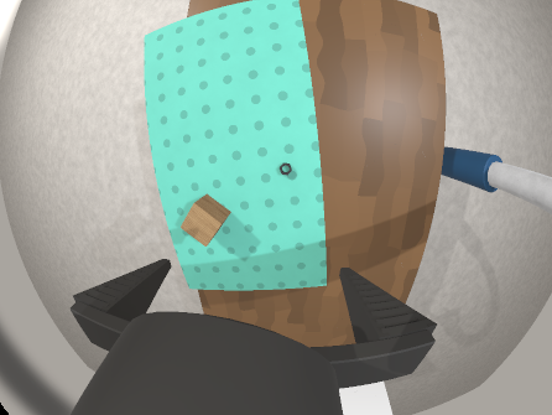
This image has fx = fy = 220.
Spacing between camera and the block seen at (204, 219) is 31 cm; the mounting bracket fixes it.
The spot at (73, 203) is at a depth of 107.6 cm.
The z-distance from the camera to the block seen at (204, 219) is 31 cm.
